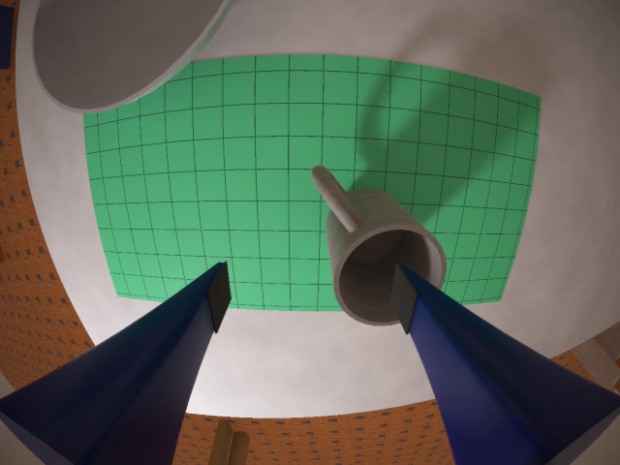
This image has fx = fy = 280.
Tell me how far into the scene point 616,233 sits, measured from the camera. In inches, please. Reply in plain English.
Measured from the camera, point 616,233 is 8.9 inches away.
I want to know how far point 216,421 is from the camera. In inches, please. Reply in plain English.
The distance from the camera to point 216,421 is 58.8 inches.
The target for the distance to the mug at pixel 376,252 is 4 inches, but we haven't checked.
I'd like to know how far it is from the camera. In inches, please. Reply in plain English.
Measured from the camera, the mug at pixel 376,252 is 8.9 inches away.
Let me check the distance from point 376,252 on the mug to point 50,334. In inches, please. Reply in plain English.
Measured in 3D, the distance from point 376,252 on the mug to point 50,334 is 89.7 inches.
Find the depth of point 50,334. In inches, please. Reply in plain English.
In camera coordinates, point 50,334 has a depth of 50.5 inches.
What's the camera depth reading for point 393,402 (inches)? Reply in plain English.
Relative to the camera, point 393,402 sits at a depth of 12.4 inches.
